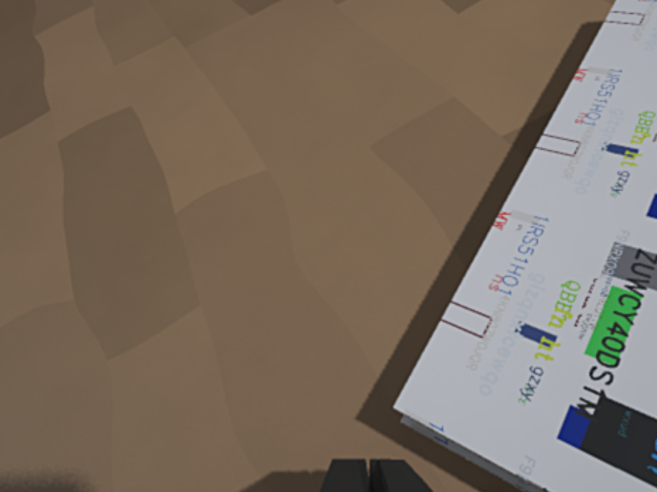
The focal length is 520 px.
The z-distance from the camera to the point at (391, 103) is 18.3cm.
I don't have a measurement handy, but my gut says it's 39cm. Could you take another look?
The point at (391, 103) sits 18.3cm from the camera.
